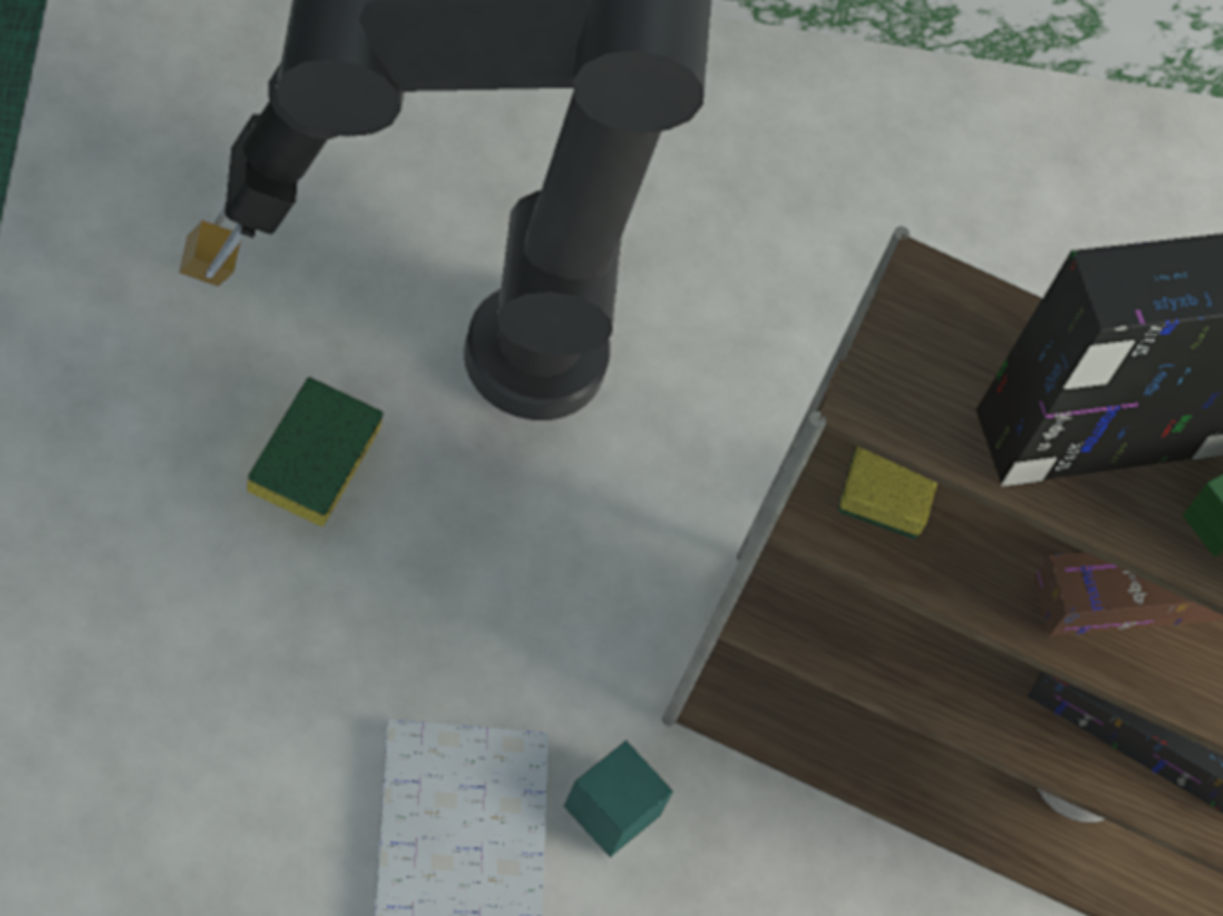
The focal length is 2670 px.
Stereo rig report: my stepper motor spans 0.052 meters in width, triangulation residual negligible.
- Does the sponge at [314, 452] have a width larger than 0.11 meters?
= nope
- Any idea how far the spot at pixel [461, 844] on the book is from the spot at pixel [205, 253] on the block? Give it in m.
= 0.54
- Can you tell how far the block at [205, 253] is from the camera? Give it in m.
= 2.22
